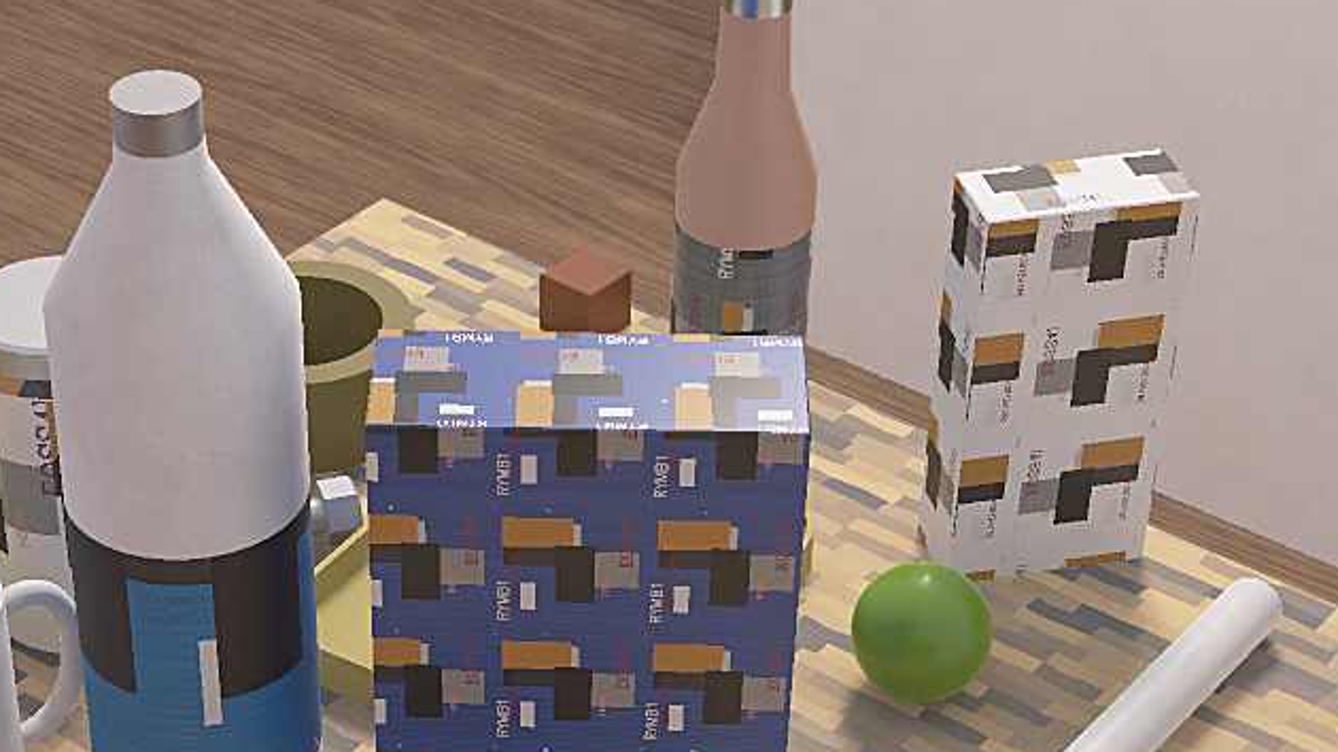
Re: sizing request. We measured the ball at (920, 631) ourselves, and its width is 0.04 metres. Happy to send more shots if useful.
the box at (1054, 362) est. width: 0.07 metres.
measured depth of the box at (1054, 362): 0.91 metres.
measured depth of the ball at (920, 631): 0.88 metres.
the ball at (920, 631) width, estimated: 0.04 metres.
